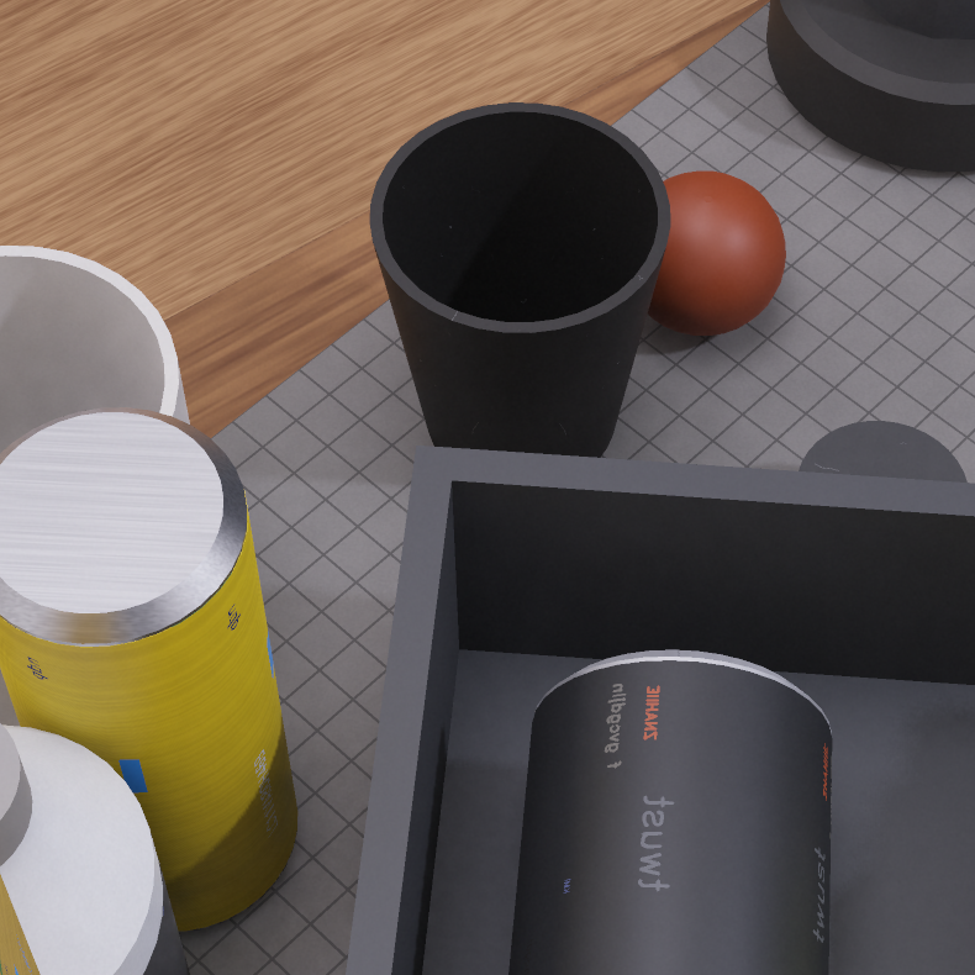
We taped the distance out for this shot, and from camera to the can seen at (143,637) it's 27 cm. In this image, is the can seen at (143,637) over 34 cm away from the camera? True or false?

False

